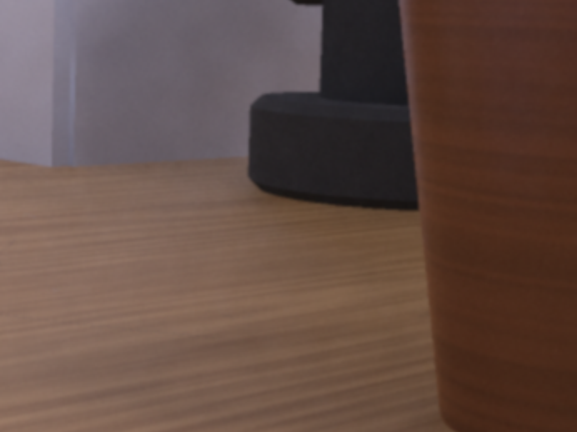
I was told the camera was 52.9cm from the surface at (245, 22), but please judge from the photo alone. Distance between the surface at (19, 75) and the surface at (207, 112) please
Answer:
Around 8.8cm.
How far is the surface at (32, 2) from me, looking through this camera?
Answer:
Around 60.1cm.
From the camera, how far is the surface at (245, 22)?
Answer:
Roughly 66.3cm.
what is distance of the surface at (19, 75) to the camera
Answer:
Around 61.1cm.
